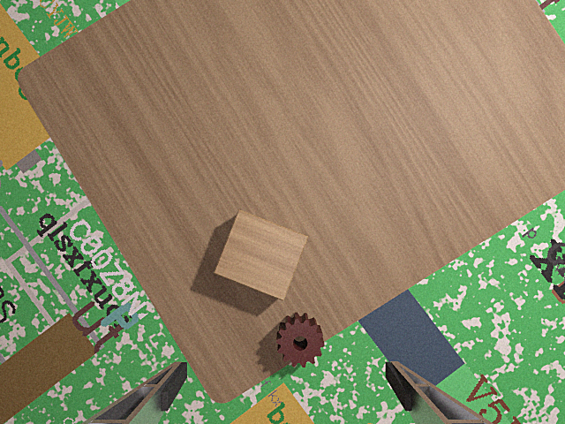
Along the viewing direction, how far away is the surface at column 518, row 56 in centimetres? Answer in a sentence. The surface at column 518, row 56 sits about 28.8 cm away.
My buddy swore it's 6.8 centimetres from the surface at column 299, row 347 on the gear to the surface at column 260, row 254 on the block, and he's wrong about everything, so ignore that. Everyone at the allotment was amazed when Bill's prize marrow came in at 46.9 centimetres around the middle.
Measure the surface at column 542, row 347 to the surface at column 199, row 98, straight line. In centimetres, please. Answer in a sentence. It comes to 30.3 cm.
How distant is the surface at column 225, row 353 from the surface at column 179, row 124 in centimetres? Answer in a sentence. It's about 16.8 cm.
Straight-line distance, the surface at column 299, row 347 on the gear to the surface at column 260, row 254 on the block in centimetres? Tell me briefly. Around 7 cm.
